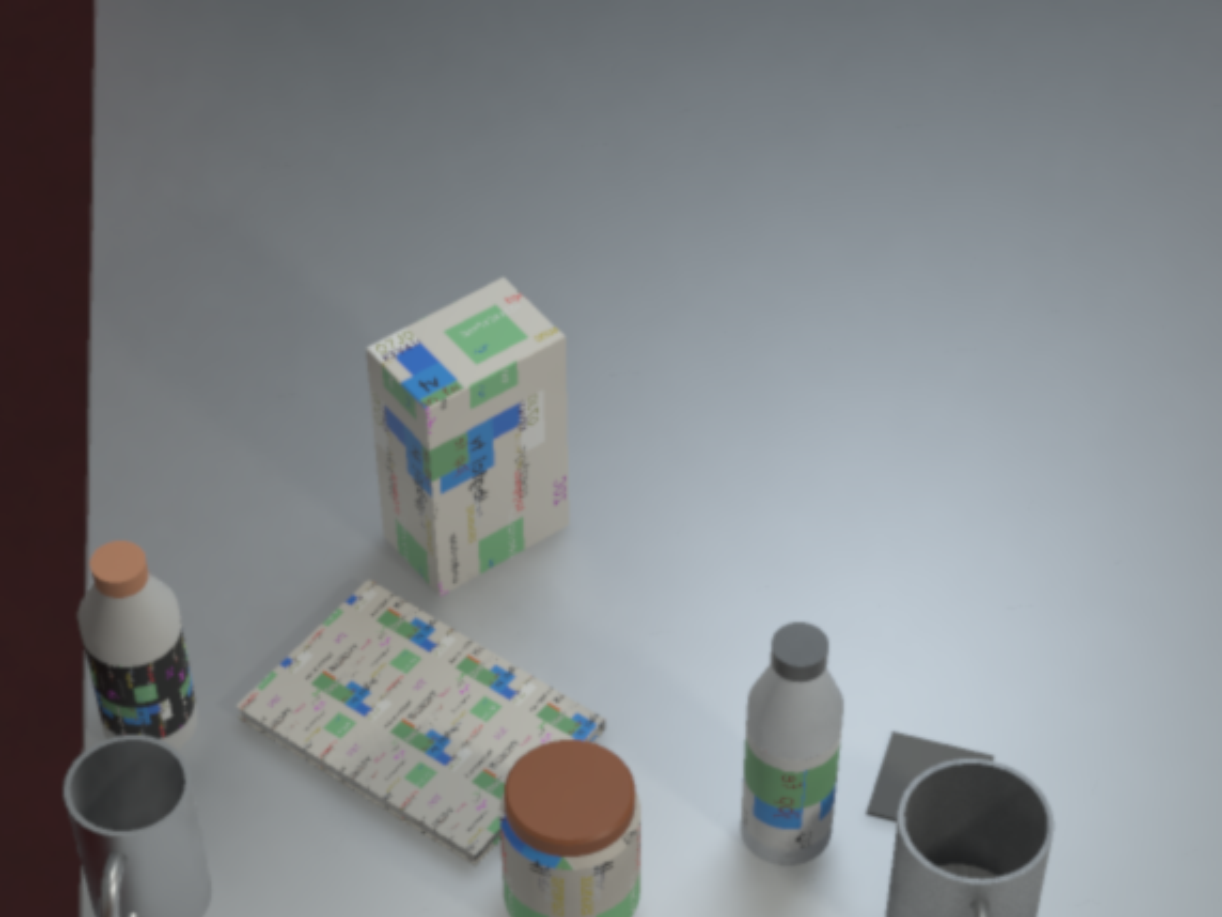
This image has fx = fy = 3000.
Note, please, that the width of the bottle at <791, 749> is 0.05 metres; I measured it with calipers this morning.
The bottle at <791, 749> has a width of 0.05 metres.
